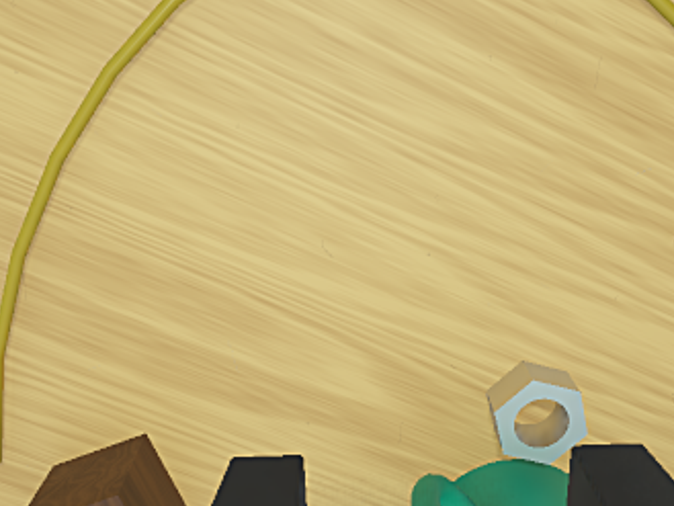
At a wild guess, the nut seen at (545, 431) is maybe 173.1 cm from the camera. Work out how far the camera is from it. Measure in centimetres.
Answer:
28.1 centimeters.
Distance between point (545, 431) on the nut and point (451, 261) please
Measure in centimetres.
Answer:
7.8 centimeters.
